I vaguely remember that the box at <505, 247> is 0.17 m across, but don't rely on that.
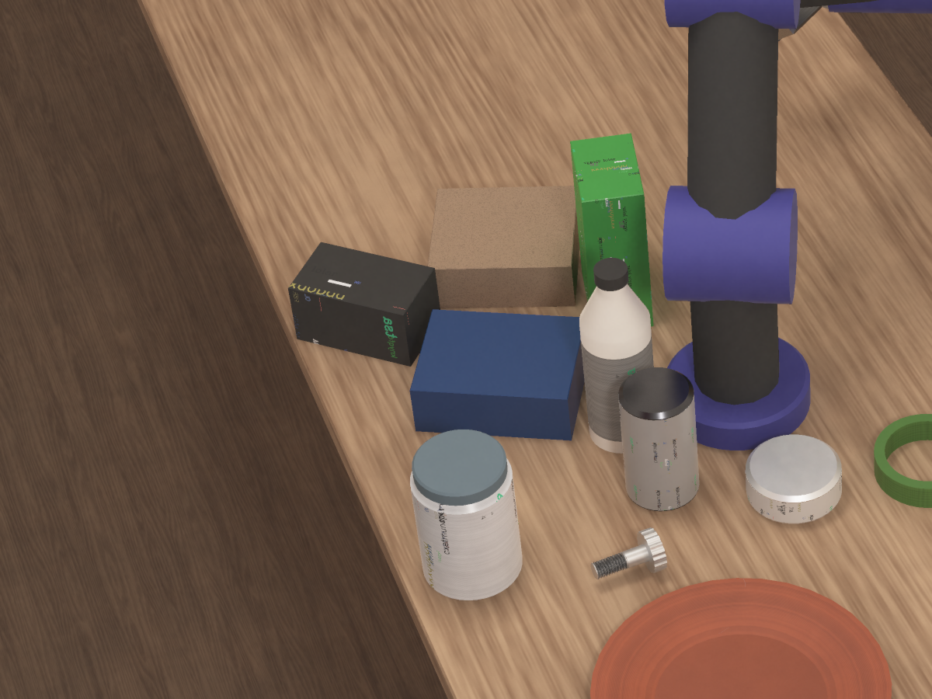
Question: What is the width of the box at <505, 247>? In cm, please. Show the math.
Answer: Distance ~ 292.0 cm
Opposite edges: (429, 248), (578, 245)
Apparent size = sqrt((578 - 429)**2 + (248 - 245)**2) = 149 px
Focal length ~ 3040 px
Real size = distance * apparent size / focal length = 292.0 * 149 / 3040 = 14.3 cm
